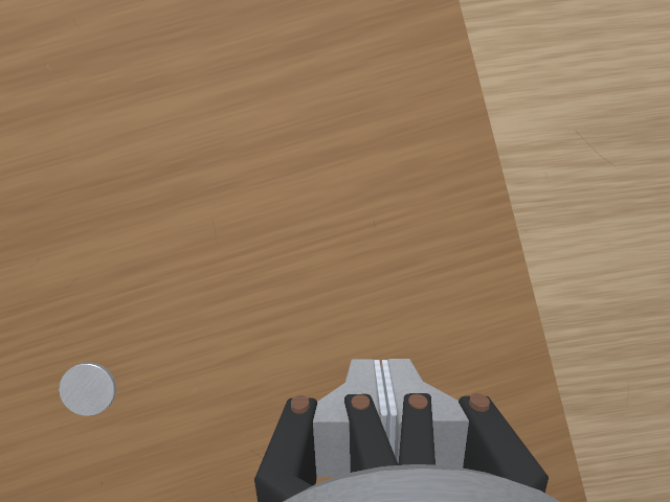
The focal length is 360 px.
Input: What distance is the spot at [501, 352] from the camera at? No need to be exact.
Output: about 6 in
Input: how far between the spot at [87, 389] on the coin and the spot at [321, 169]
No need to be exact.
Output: about 5 in
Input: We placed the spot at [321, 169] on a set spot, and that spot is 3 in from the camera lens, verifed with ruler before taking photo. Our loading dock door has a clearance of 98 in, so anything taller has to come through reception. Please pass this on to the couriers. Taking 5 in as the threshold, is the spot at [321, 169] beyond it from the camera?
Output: no
